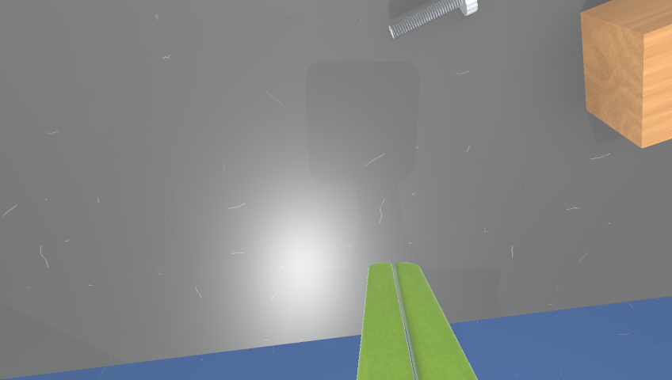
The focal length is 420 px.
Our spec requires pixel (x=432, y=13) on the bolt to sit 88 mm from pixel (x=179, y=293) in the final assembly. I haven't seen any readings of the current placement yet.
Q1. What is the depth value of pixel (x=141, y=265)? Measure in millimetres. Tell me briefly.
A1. Depth: 247 mm.

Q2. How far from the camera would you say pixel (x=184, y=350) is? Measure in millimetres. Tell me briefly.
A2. Approximately 291 mm.

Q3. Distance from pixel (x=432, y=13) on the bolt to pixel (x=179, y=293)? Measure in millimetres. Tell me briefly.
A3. 214 mm

